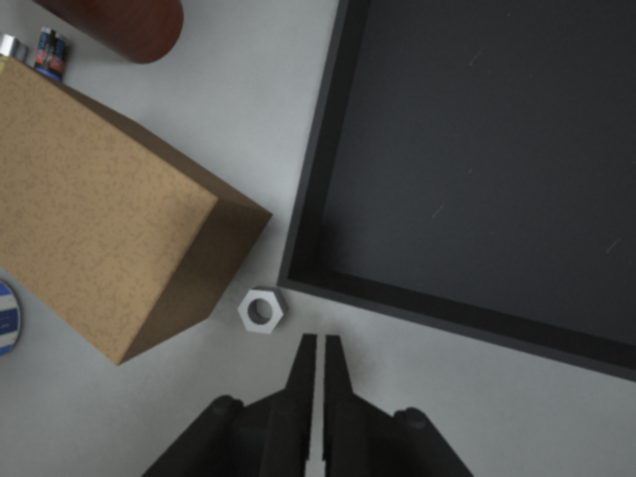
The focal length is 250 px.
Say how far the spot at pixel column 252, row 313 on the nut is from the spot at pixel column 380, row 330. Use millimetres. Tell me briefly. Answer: approx 81 millimeters
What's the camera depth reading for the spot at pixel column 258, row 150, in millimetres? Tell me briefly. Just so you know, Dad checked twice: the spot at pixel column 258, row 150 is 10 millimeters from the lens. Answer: Roughly 168 millimeters. The 10 millimeters figure must have the wrong number or unit.
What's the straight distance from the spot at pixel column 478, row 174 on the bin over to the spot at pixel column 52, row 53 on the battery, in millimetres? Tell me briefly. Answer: Looks like 304 millimeters.
